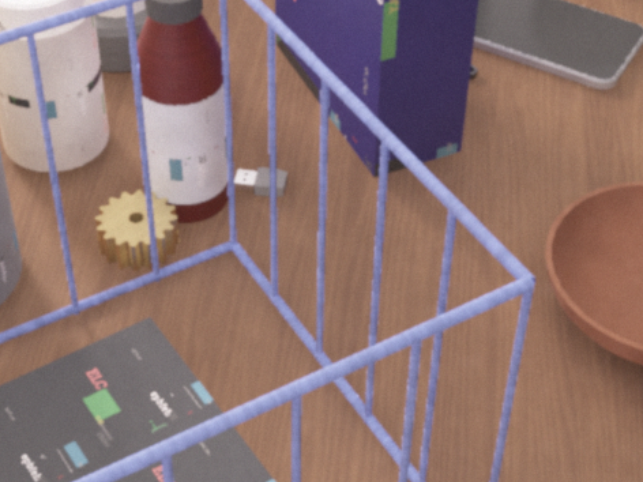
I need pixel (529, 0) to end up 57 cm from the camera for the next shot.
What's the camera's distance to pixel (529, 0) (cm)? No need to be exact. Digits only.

90

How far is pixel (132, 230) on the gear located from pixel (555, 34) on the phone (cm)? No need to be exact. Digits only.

33

